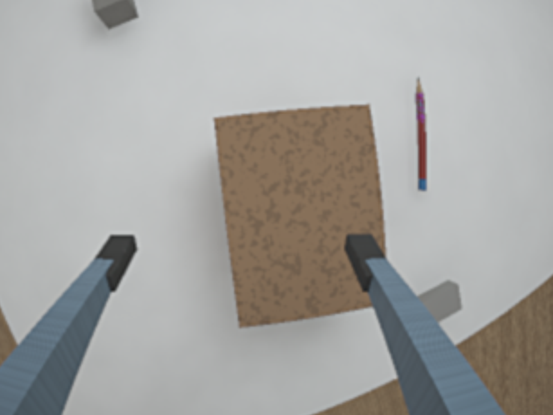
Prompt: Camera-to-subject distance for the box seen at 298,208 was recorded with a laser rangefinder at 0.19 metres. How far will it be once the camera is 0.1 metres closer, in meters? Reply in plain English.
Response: It works out to 0.09 metres.

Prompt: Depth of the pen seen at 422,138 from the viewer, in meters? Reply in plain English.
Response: The camera is 0.276 metres from the pen seen at 422,138.

